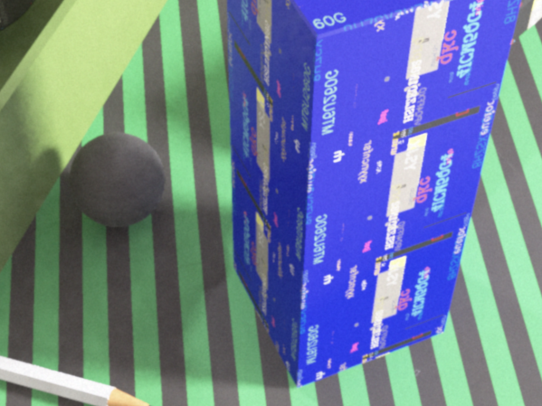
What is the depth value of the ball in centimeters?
~49.5 centimeters
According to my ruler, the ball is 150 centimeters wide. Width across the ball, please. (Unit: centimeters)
About 4.2 centimeters, going by the photo. Is 150 centimeters a typo?
